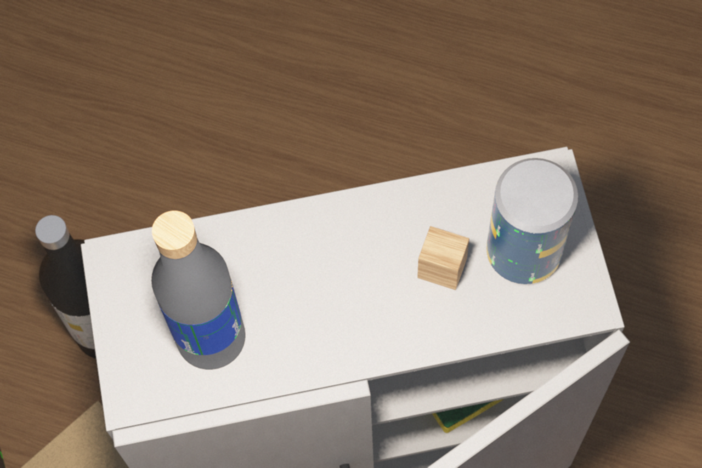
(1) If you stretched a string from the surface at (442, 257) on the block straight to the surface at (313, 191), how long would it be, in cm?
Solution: 58
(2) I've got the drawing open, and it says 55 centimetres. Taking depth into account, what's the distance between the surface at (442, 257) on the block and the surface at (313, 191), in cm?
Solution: 55
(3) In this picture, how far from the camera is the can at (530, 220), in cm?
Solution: 107
